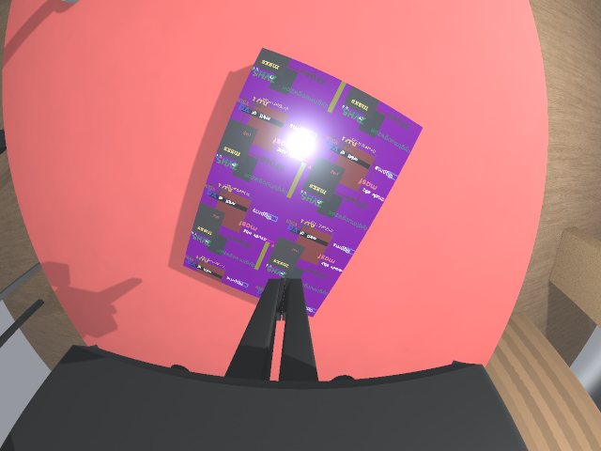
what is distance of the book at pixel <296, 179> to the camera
21.8 centimetres
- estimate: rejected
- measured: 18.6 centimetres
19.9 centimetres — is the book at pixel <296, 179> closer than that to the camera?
yes
